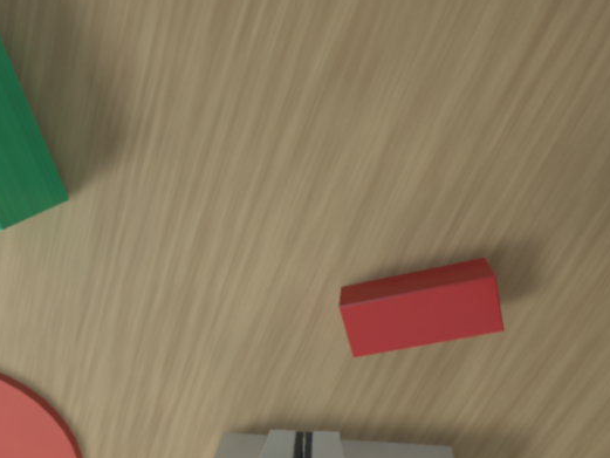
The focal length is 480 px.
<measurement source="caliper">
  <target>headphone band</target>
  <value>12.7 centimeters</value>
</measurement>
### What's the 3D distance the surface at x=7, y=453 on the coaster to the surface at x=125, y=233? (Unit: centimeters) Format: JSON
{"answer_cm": 13.6}

